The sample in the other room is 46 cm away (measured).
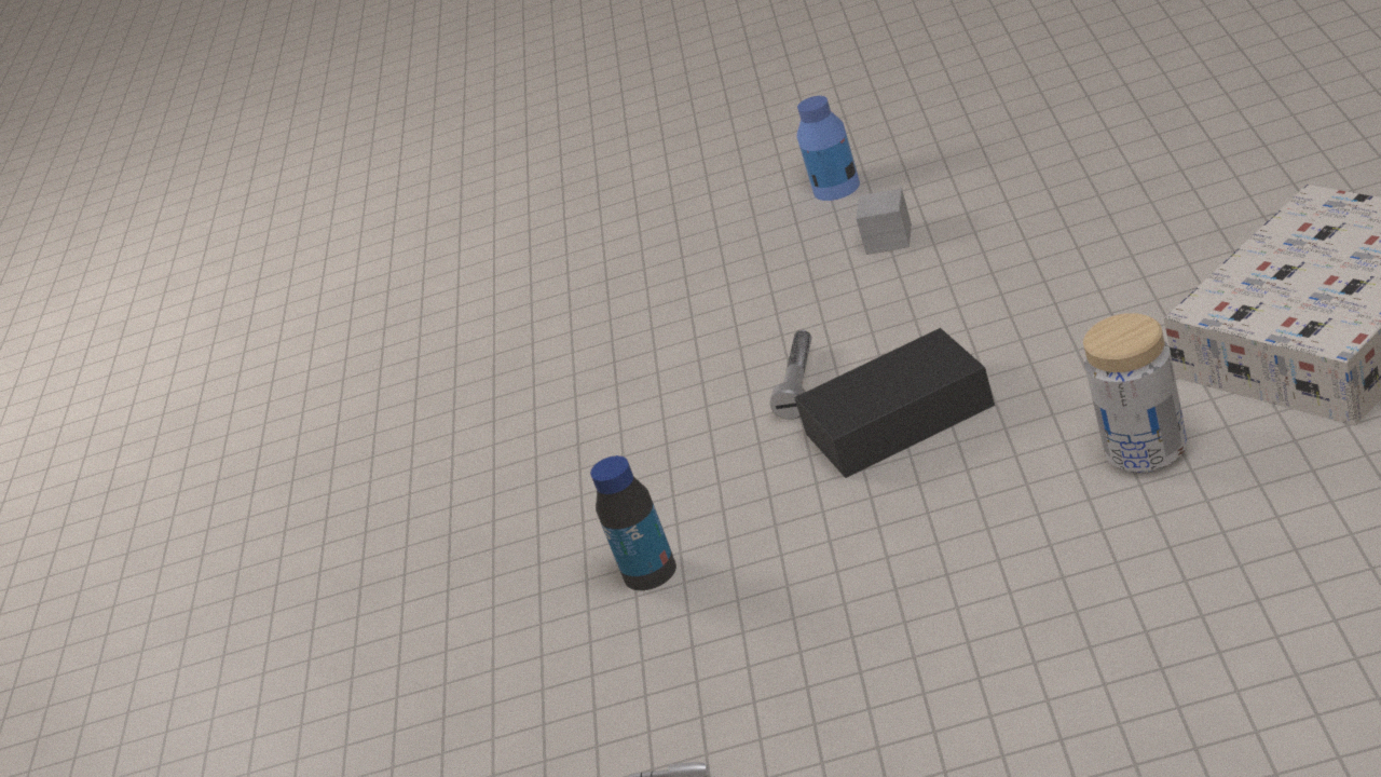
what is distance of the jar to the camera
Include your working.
Physical size ~ 11.7 cm
Opposite edges: (1118, 315), (1149, 471)
Size in pixels = sqrt((1149 - 1118)**2 + (471 - 315)**2) = 159 px
Focal length ~ 2040 px
Distance from the camera = focal length * physical size / size in pixels = 2040 * 11.7 / 159 = 150.1 cm
